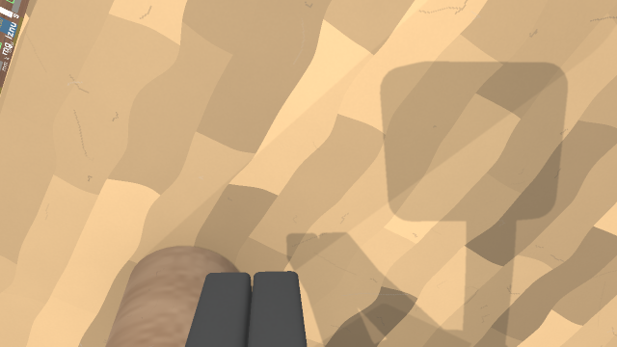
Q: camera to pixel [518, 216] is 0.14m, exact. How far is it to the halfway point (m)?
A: 0.07m
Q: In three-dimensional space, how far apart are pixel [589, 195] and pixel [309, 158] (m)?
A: 0.074m
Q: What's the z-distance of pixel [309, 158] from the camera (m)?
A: 0.128m
